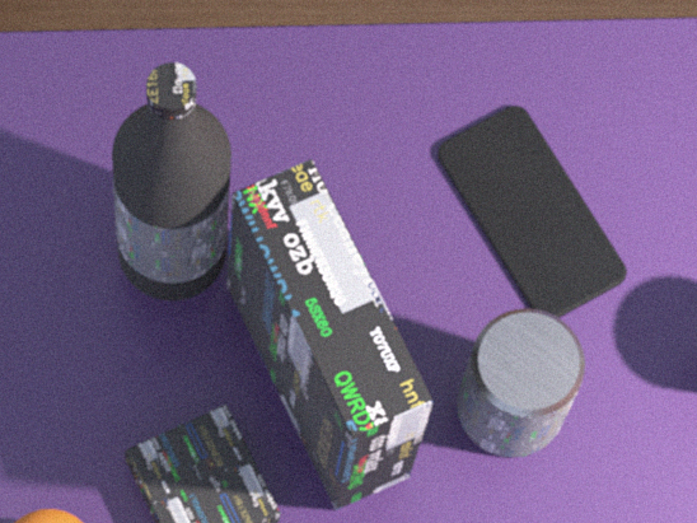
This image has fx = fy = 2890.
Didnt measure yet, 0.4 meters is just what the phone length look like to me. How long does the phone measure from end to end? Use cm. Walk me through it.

Depth ~ 201.8 cm
Edge pixels: (477, 125), (587, 302)
Size in pixels = sqrt((587 - 477)**2 + (302 - 125)**2) = 208 px
Actual size = depth * size in pixels / focal length = 201.8 * 208 / 2890 = 14.5 cm
